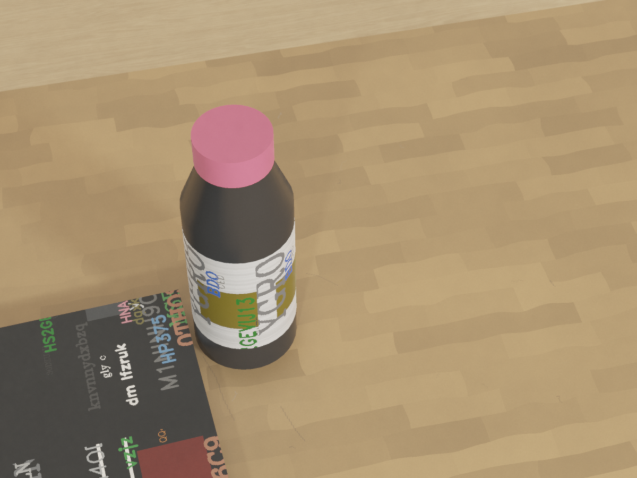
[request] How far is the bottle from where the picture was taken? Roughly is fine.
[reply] Relative to the camera, the bottle sits at a depth of 0.48 m.
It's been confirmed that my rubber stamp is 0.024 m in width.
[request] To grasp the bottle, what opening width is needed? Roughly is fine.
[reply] The bottle has a width of 0.04 m.
